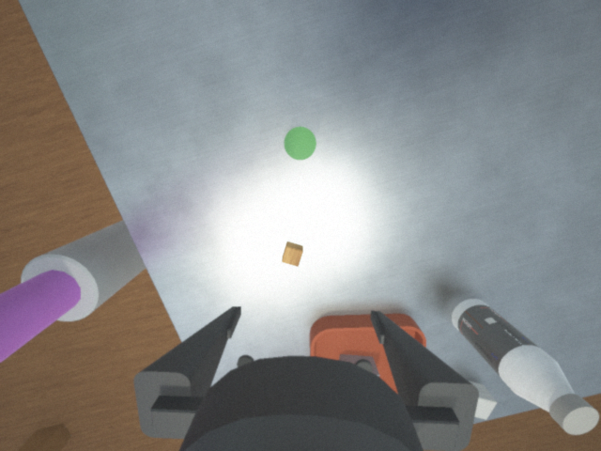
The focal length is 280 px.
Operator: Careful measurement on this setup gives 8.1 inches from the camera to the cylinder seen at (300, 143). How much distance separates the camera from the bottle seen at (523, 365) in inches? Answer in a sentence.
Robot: The camera depth at the bottle seen at (523, 365) is 8.5 inches.
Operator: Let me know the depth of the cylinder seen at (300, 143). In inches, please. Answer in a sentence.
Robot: Measured from the camera, the cylinder seen at (300, 143) is 8.1 inches away.
